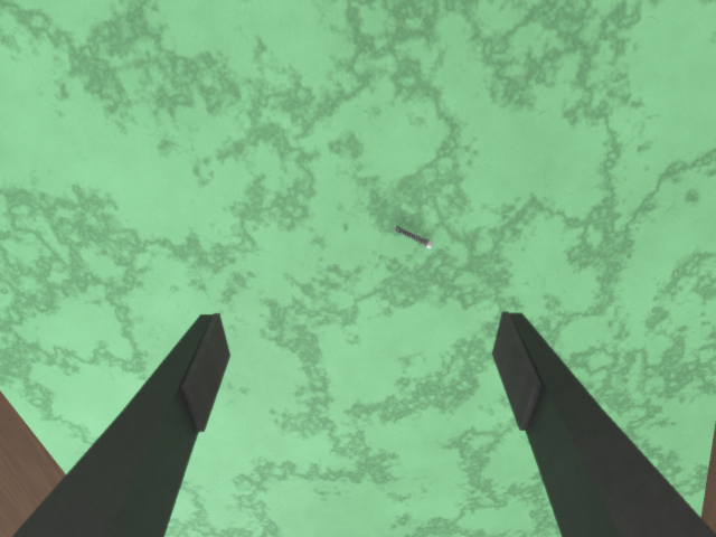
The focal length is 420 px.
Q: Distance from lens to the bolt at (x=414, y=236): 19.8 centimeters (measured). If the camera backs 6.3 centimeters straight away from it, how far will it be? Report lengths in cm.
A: Going by the figure you gave, it's 26.1 centimeters.
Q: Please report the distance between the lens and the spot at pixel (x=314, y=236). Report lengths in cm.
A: The camera is 20.1 centimeters from the spot at pixel (x=314, y=236).
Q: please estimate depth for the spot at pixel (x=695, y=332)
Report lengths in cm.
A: That's 22.8 centimeters.
